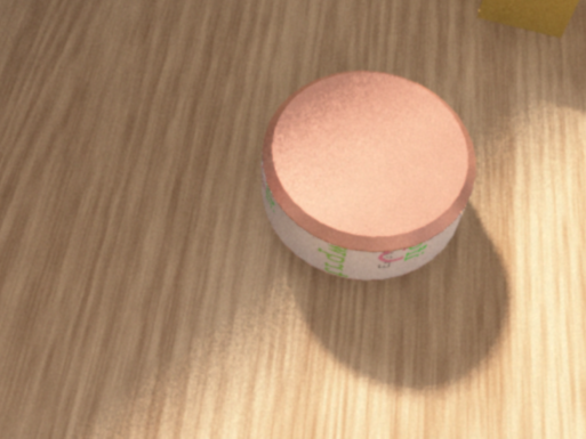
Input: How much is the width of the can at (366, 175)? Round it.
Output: Something like 0.08 m.
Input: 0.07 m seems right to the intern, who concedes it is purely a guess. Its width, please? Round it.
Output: Approximately 0.08 m.
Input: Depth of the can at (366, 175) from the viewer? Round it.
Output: About 0.31 m from the camera.
